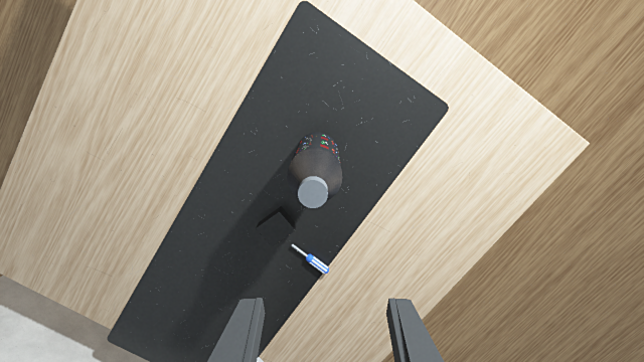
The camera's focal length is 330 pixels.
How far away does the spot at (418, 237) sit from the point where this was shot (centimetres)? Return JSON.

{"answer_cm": 55.1}

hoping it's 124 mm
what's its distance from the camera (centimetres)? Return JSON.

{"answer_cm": 55.1}

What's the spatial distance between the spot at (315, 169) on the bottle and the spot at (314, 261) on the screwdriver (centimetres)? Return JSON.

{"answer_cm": 25}

